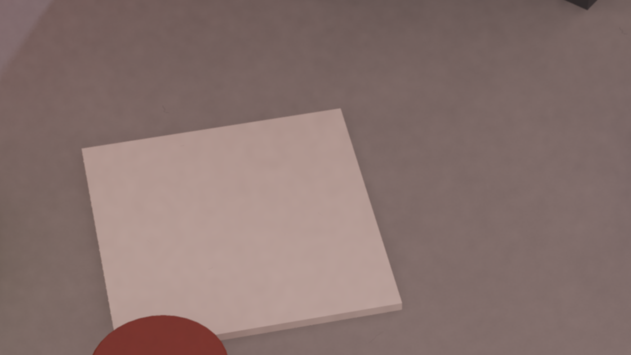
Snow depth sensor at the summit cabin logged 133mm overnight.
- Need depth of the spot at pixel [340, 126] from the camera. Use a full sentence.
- The z-distance from the camera to the spot at pixel [340, 126] is 781mm.
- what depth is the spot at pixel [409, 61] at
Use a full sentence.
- Along the camera's viewing axis, the spot at pixel [409, 61] is 813mm out.
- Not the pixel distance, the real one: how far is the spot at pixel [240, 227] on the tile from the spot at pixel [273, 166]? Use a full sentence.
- The distance from the spot at pixel [240, 227] on the tile to the spot at pixel [273, 166] is 35mm.
